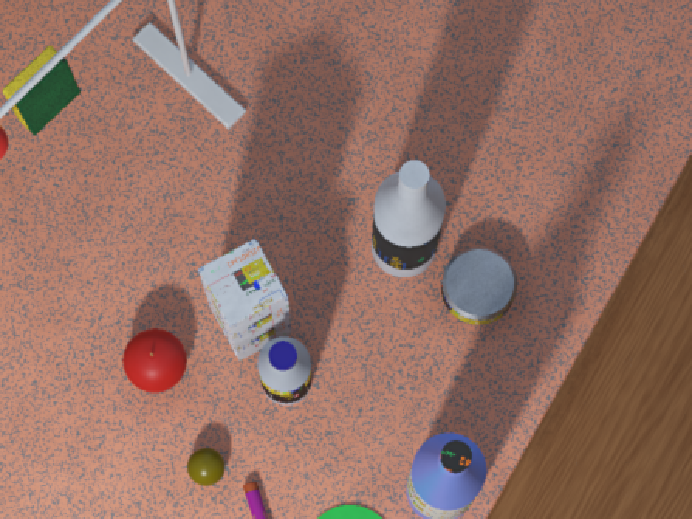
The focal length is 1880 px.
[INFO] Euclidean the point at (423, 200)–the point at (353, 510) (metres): 0.4
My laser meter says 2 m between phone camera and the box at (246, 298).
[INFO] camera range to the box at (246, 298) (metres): 2
